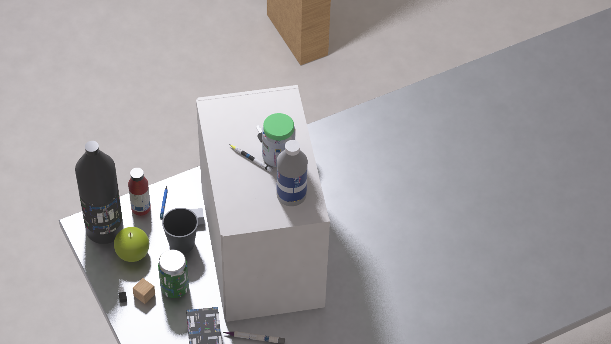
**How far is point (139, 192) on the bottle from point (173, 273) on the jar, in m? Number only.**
0.24

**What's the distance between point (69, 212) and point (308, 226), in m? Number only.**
1.66

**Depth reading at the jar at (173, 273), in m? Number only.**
3.24

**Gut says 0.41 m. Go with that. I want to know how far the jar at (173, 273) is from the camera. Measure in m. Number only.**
3.24

